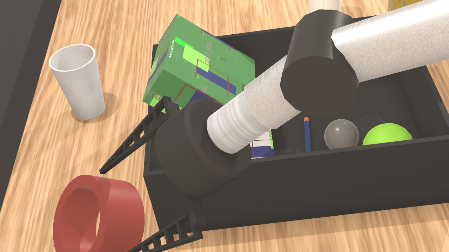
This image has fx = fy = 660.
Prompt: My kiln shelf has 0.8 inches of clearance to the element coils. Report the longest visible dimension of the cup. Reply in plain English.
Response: Roughly 5.1 inches at its longest.

